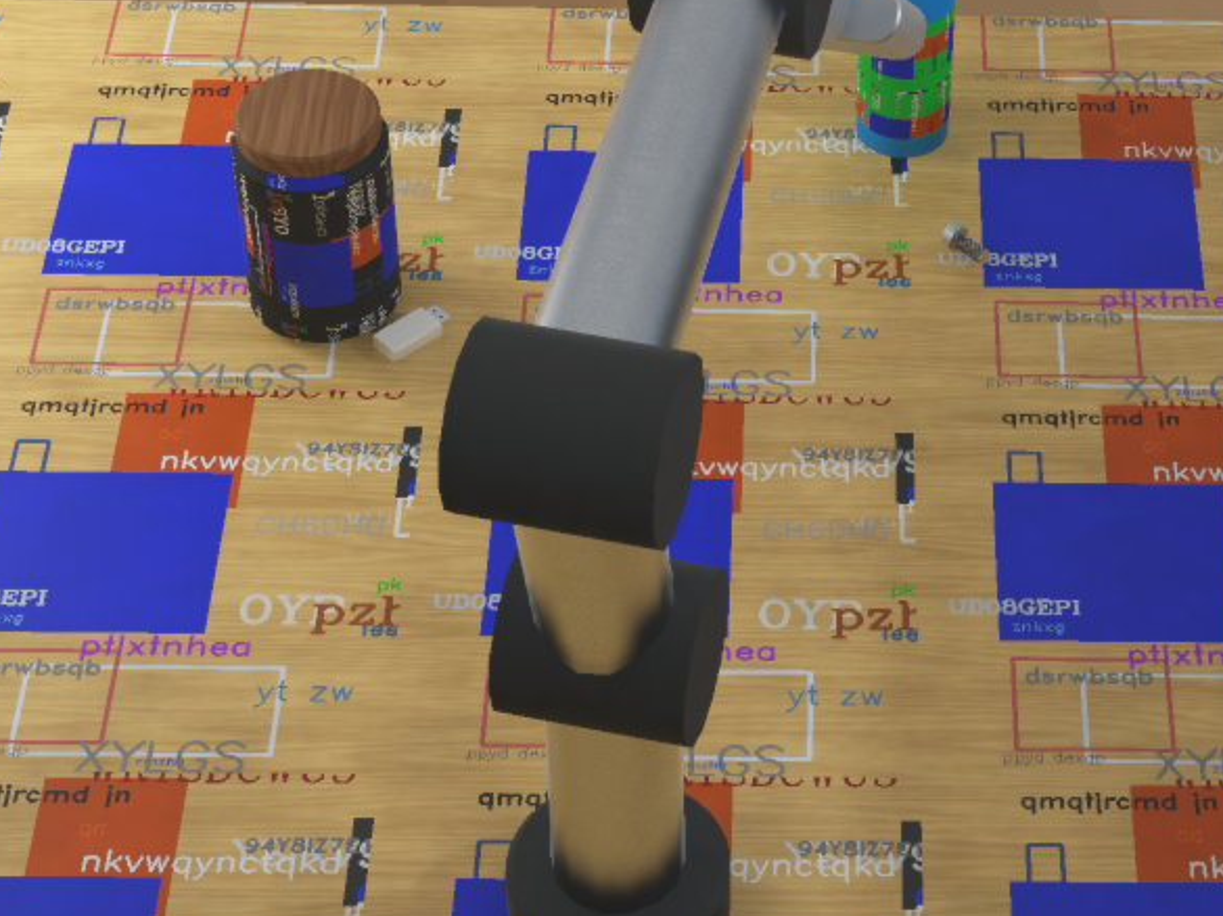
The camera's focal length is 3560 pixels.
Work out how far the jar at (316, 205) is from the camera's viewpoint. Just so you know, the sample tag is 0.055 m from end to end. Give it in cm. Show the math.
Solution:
Physical size: about 15.6 cm
Opposite edges: (301, 69), (331, 341)
Apparent size = sqrt((331 - 301)^2 + (341 - 69)^2) = 274 px
Distance = focal length * physical size / apparent size = 3560 * 15.6 / 274 = 202.7 cm
